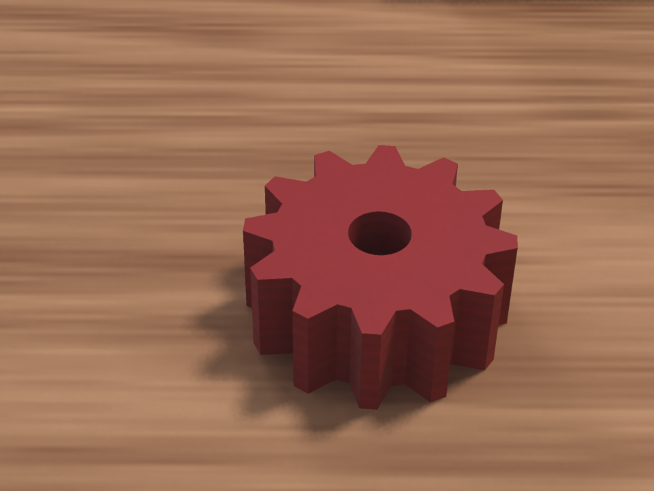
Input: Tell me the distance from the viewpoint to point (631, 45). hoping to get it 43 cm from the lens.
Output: About 35.7 cm.
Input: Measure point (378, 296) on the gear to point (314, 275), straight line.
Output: Roughly 1.3 cm.
